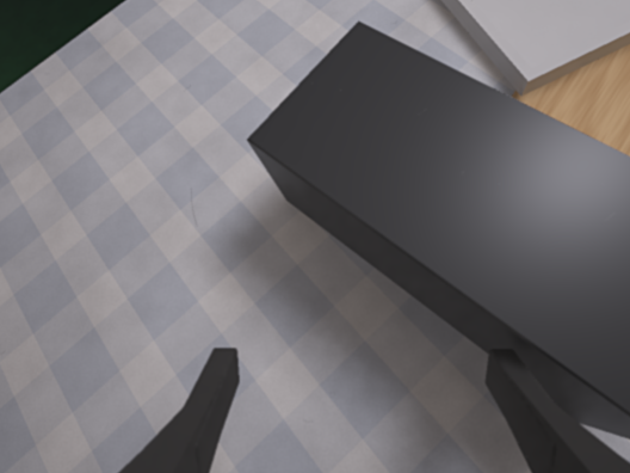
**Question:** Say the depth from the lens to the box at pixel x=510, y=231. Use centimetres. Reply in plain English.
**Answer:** Its depth is about 12.2 centimeters.

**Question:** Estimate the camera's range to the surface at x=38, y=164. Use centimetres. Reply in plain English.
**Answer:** The depth is 25.8 centimeters.

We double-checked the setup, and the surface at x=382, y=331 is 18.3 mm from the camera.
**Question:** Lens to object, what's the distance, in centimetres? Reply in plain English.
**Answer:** I think there's been a mix-up: it looks like 18.3 centimeters, not 18.3 mm.

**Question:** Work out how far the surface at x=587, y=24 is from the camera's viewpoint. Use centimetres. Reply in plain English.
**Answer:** Maybe 20.8 centimeters.

